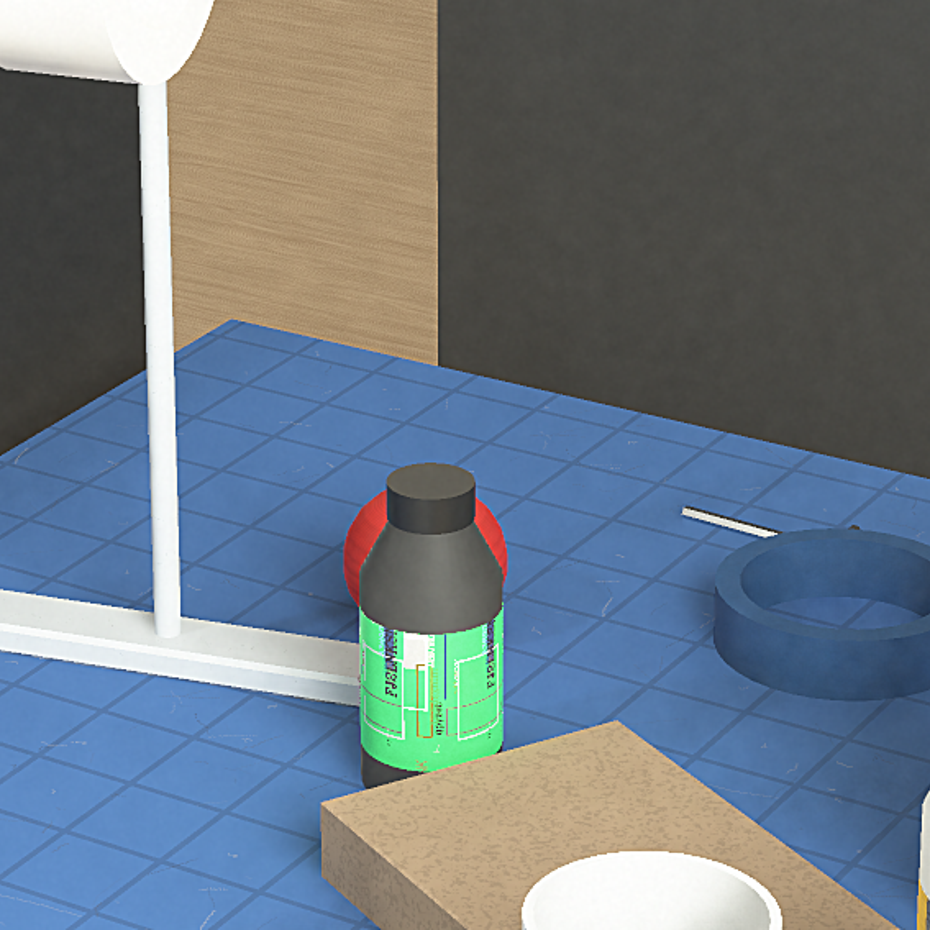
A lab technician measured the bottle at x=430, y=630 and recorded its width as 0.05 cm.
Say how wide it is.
I think there's been a mix-up: it looks like 0.05 m, not 0.05 cm.
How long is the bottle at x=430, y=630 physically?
0.1 m end to end.
